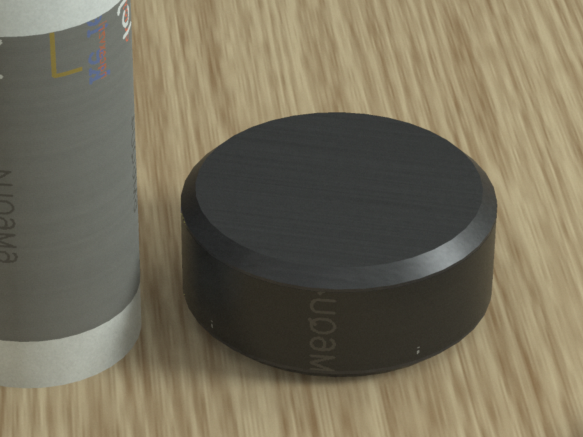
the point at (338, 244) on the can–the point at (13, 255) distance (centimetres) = 8.3
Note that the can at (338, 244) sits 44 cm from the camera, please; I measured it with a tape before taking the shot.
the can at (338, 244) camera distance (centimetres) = 44
